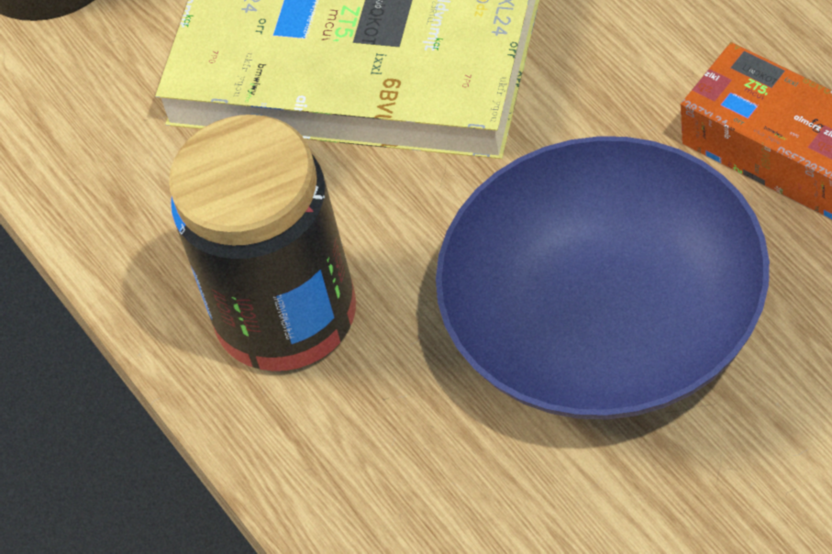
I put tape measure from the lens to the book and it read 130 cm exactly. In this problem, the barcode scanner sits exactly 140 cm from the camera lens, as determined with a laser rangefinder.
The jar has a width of 7 cm.
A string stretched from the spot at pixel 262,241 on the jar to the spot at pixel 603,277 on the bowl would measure 20 cm.
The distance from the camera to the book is 130 cm.
